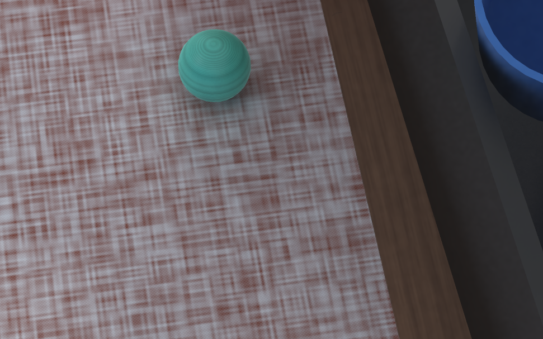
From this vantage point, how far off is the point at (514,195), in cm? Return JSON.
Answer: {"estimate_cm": 71.9}
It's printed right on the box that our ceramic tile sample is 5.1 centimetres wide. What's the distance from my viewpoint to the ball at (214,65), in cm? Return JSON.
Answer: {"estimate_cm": 86.6}
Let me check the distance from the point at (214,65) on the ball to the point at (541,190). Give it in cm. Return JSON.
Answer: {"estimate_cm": 16.2}
